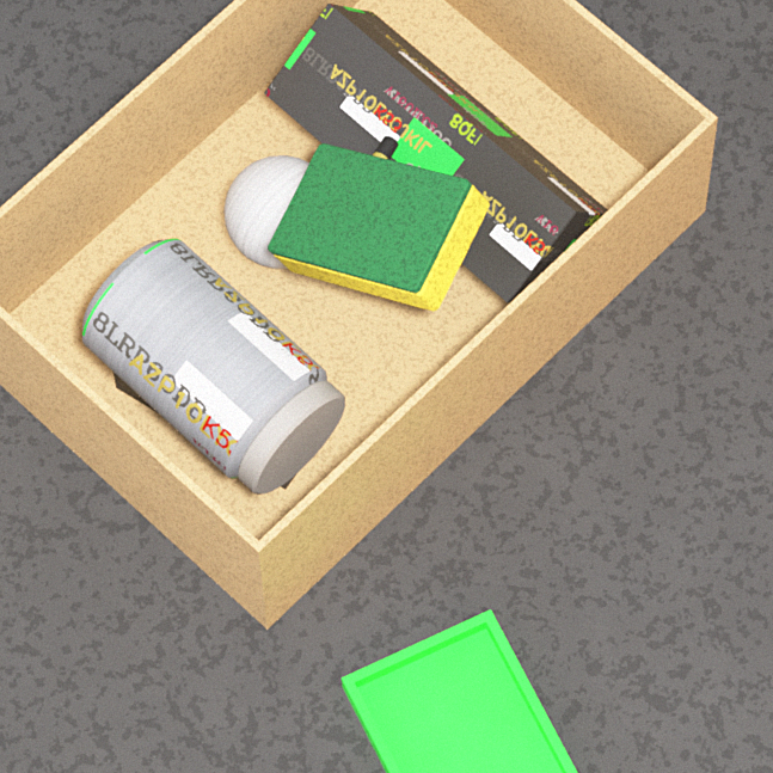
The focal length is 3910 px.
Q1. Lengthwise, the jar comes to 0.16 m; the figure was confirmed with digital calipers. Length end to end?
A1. 0.16 m

